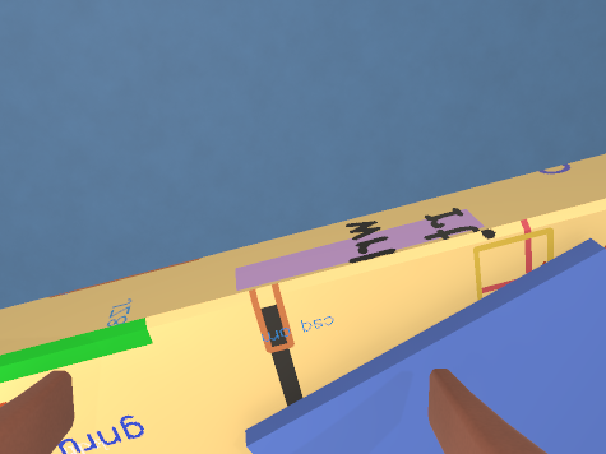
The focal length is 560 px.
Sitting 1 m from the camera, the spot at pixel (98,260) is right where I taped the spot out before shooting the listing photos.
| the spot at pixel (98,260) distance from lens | 1 m |
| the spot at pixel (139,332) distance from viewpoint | 0.122 m |
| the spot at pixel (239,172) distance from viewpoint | 0.969 m |
